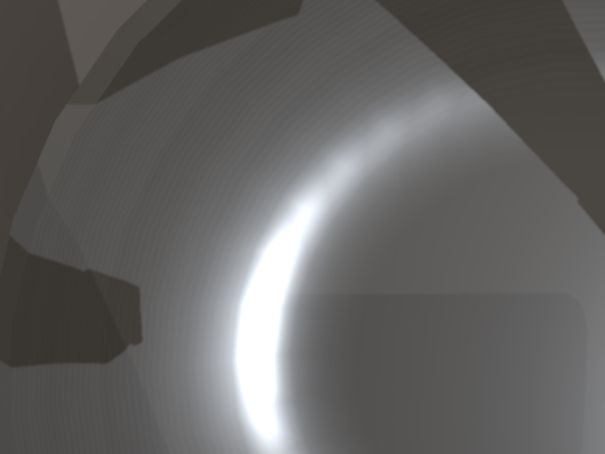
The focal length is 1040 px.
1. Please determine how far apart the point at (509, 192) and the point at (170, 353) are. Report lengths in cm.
6 centimeters
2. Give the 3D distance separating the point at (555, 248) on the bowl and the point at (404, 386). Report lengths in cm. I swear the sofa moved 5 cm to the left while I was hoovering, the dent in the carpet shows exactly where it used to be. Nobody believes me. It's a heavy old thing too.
3.5 centimeters
